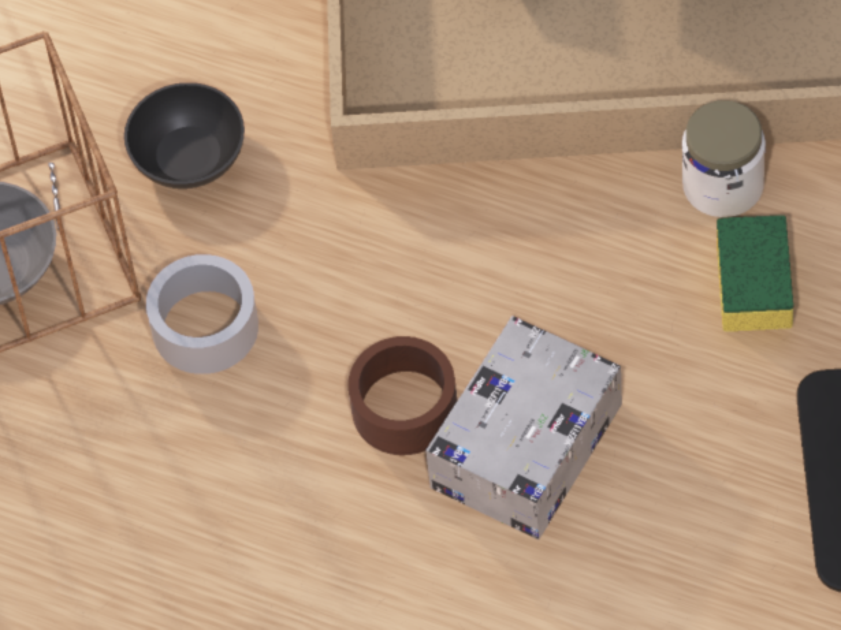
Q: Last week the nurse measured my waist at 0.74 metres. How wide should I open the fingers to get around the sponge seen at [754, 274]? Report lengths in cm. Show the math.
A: Distance ≈ 367.3 cm
Endpoints: (720, 275), (789, 270)
Span in the image = √((789 − 720)² + (275 − 270)²) = 69 px
Focal length ≈ 4070 px
Physical span = distance × span in the image / focal length = 367.3 × 69 / 4070 = 6.2 cm
